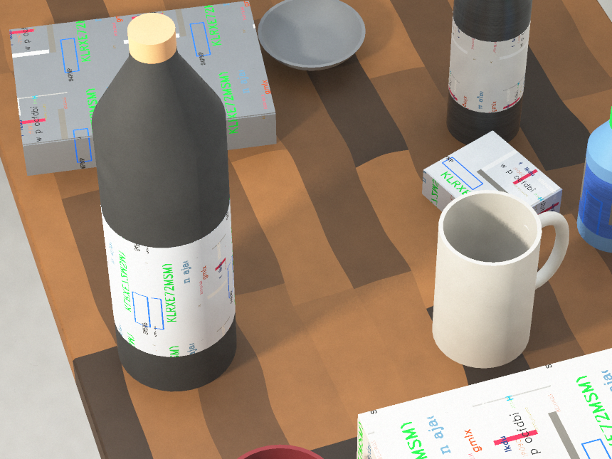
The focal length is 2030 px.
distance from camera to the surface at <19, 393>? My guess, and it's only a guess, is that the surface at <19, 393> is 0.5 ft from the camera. Roughly 8.2 ft
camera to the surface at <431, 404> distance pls Roughly 4.5 ft
